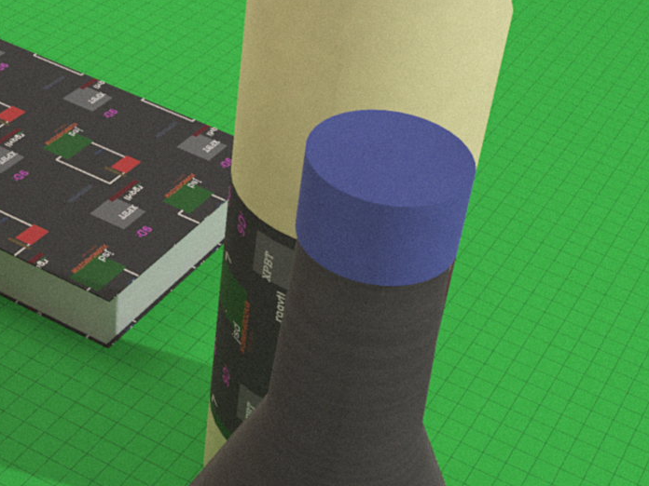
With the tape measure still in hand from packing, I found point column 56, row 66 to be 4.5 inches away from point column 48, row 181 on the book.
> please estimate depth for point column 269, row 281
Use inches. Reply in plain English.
Depth: 18.2 inches.
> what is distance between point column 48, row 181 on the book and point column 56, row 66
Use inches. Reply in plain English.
It's 4.5 inches.
